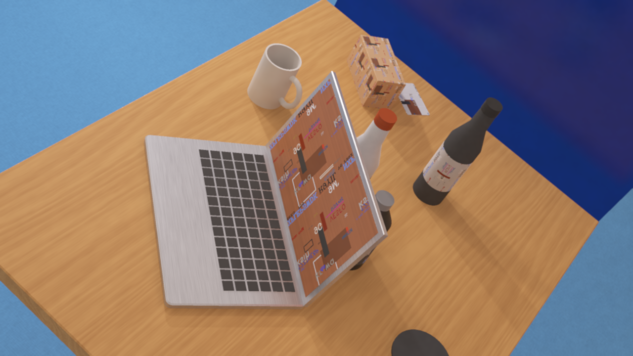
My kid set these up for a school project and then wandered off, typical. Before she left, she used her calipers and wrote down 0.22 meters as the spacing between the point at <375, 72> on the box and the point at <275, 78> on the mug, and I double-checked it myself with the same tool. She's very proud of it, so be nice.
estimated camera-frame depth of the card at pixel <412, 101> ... 1.68 meters
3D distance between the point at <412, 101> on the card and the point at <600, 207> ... 0.46 meters
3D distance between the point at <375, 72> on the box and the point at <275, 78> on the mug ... 0.22 meters
